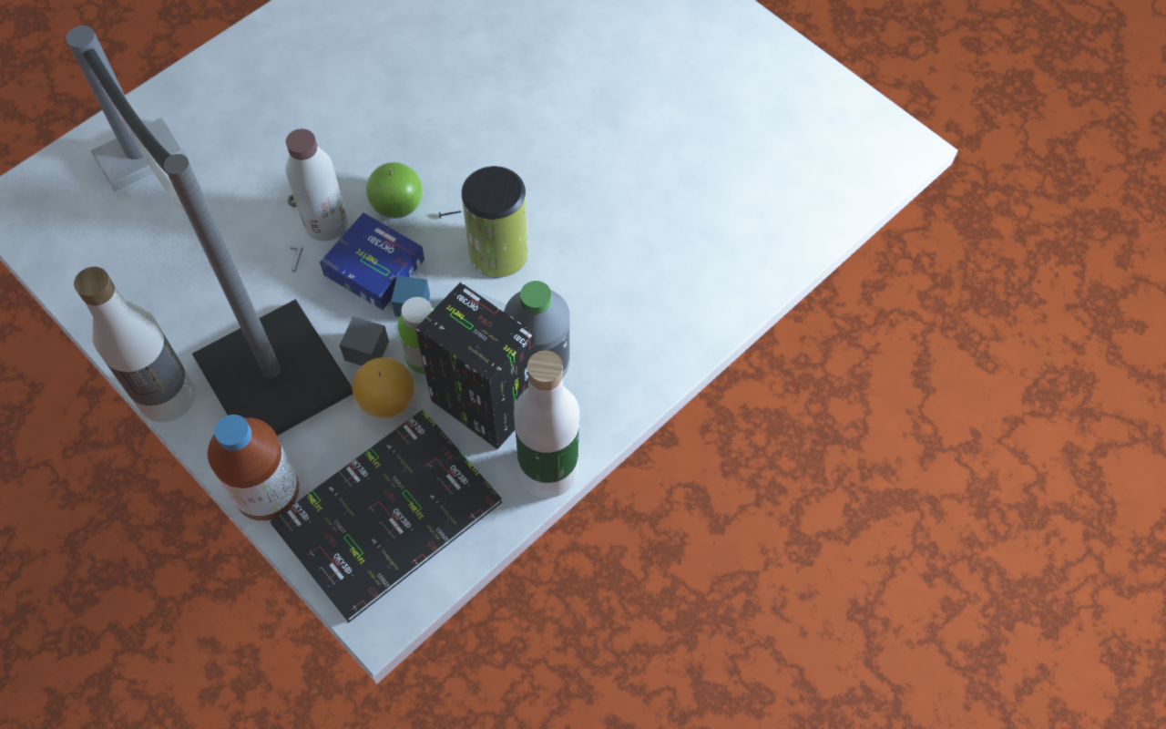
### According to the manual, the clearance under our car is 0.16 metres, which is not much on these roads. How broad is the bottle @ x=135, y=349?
0.06 metres

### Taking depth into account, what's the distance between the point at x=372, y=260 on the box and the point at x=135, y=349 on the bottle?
0.28 metres

